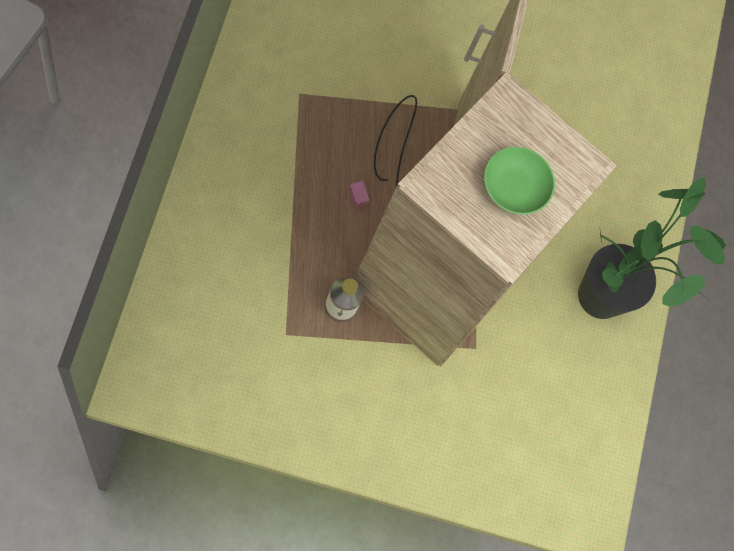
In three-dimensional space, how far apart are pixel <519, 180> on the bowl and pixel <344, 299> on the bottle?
0.5 meters
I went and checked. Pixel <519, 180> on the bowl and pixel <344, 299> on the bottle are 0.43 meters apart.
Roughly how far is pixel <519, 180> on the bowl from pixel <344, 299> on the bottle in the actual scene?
0.43 meters
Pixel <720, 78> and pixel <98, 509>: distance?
1.97 meters
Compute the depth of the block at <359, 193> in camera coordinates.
2.19 meters
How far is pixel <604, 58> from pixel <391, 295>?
0.7 meters
